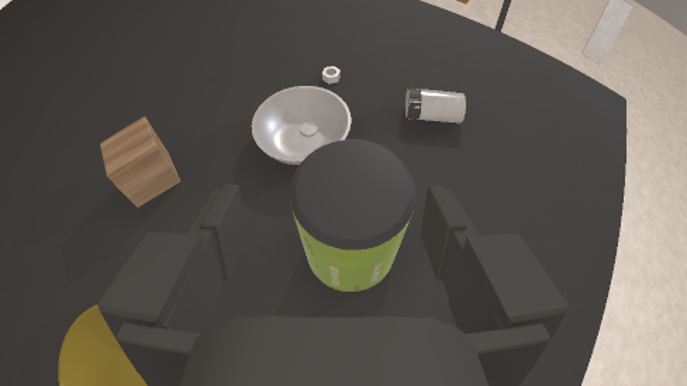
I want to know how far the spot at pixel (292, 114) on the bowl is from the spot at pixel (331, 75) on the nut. about 7.2 centimeters
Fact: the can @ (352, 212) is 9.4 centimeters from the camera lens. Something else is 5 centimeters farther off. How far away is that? 14.4 centimeters
